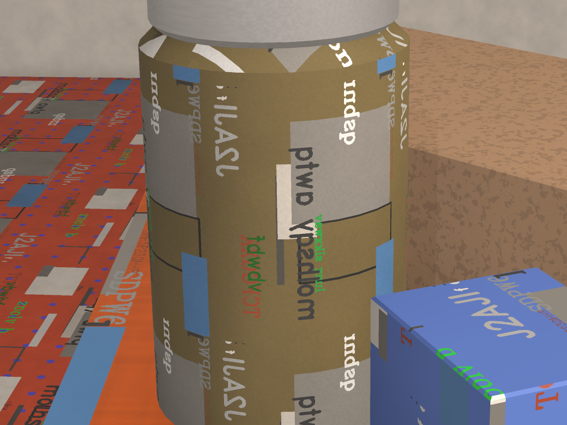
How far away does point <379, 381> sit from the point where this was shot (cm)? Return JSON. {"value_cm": 37.5}
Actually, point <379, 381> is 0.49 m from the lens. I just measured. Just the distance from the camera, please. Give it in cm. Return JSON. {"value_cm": 49}
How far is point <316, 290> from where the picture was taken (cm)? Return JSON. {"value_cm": 47.9}
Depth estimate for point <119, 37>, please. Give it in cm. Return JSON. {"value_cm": 443.2}
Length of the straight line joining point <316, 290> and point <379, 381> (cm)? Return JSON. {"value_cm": 4.1}
